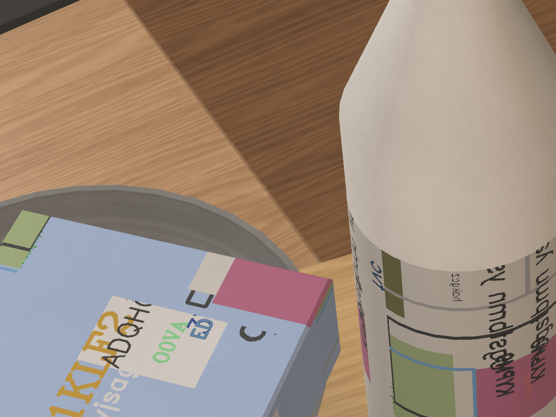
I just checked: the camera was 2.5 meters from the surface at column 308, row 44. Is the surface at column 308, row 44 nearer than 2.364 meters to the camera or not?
nope
